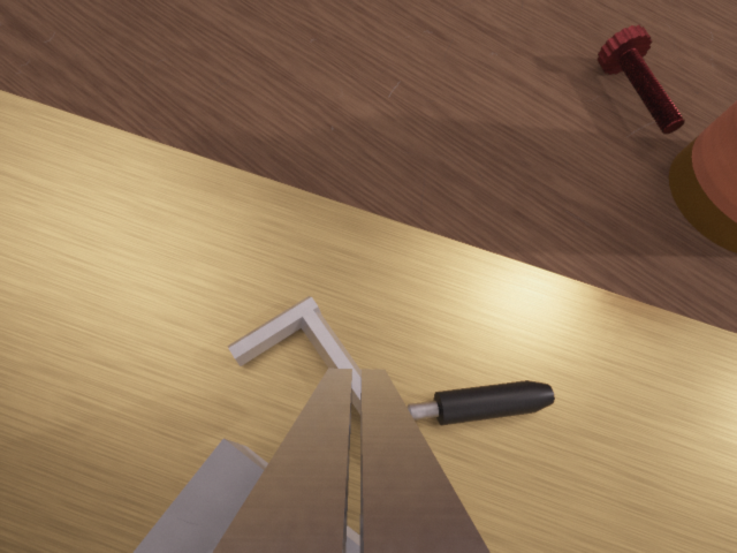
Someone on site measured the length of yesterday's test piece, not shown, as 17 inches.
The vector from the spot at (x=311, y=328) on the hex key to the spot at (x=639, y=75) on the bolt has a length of 8 inches.
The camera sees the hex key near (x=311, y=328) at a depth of 6 inches.
